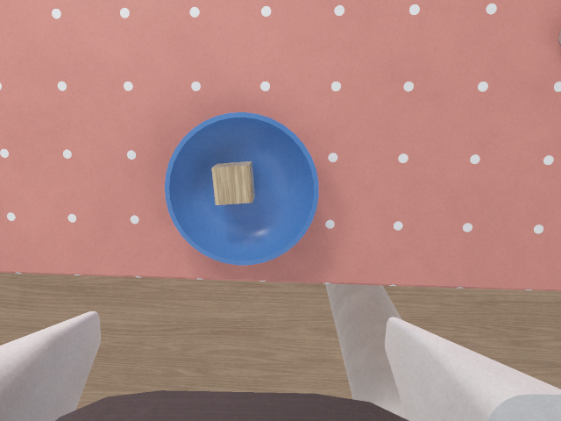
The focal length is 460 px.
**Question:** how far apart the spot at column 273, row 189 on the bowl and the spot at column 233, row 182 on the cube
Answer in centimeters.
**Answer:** ~3.4 cm

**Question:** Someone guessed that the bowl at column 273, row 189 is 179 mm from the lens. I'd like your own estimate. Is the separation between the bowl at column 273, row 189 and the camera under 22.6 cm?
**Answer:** no

